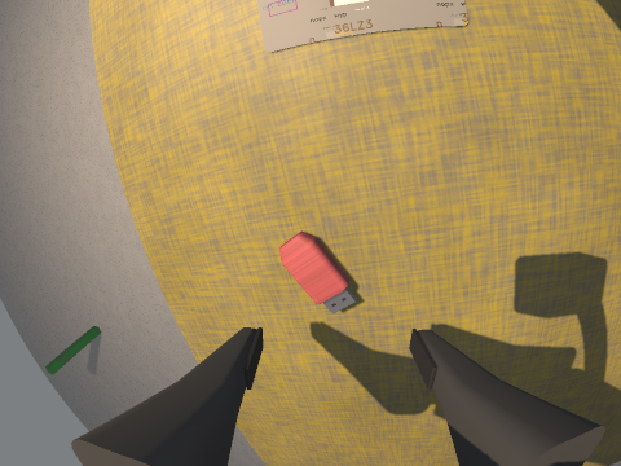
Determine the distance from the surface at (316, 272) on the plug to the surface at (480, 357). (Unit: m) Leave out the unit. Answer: 0.105
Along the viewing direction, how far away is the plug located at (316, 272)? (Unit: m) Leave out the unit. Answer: 0.136
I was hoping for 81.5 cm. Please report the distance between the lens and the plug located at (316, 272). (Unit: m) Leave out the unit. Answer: 0.136
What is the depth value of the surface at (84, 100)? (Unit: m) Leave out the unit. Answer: 0.987
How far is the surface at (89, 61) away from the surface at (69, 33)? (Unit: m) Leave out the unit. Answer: 0.277
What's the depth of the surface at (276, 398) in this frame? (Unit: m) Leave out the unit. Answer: 0.195
